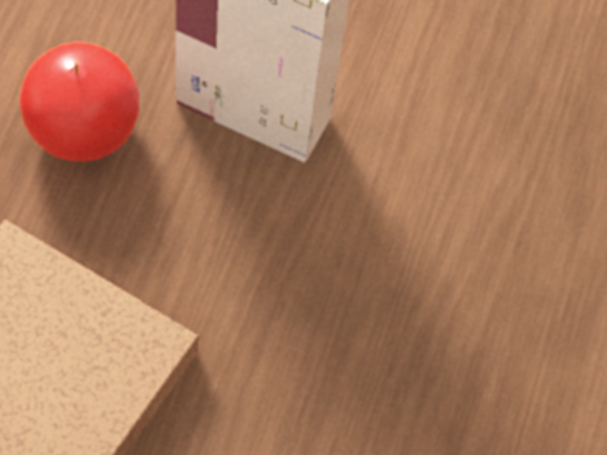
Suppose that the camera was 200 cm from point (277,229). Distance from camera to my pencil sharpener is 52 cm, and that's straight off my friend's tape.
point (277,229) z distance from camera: 200 cm.
